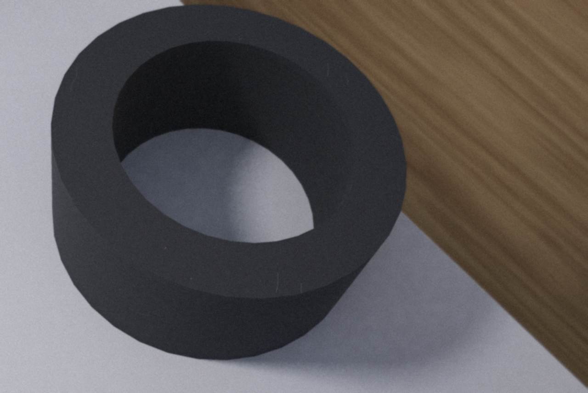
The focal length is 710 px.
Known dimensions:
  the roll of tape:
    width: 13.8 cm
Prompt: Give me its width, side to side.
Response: 13.8 cm

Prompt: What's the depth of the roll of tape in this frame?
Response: roughly 33.4 cm

